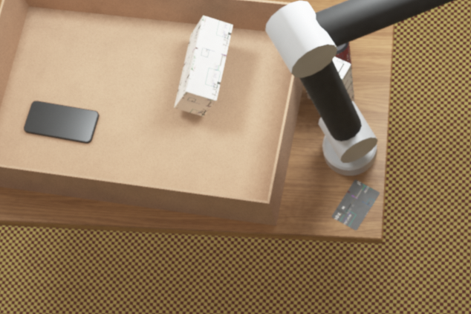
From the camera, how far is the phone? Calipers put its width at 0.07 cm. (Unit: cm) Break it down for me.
0.07 cm can't be right, so I'll go by the picture.
Actual size ≈ 6.7 cm
Edge pixels: (58, 137), (64, 105)
Size in the image = √((64 − 58)² + (137 − 105)²) = 33 px
Focal length ≈ 1160 px
Distance = focal length × actual size ÷ size in the image = 1160 × 6.7 ÷ 33 = 235.5 cm
